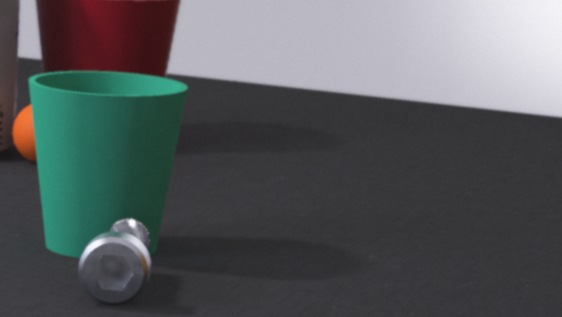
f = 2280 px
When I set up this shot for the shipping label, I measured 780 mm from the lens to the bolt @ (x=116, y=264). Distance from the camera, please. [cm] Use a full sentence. The distance between the lens and the bolt @ (x=116, y=264) is 78 cm.
